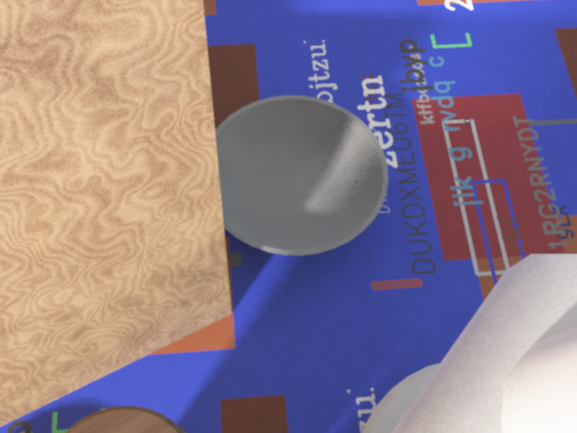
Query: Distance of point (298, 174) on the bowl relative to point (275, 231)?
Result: Approximately 4.5 cm
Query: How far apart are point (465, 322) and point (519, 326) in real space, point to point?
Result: Approximately 17.9 cm
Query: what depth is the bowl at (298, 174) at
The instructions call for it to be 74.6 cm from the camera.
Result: Approximately 51.8 cm
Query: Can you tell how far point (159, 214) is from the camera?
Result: Approximately 33.7 cm
